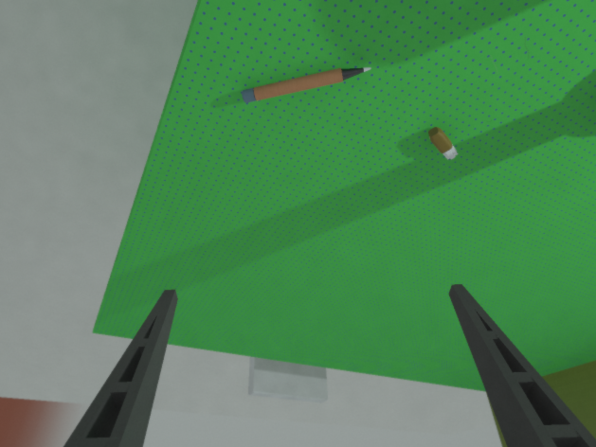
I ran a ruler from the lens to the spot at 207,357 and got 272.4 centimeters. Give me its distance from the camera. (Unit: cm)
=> 272.4 cm
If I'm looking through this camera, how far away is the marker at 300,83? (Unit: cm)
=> 34.6 cm
